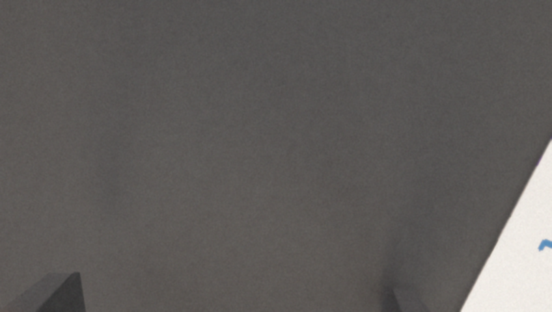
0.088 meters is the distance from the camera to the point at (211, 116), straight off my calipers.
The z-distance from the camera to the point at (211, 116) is 0.088 meters.
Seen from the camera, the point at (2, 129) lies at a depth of 0.1 meters.
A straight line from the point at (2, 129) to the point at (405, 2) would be 0.096 meters long.
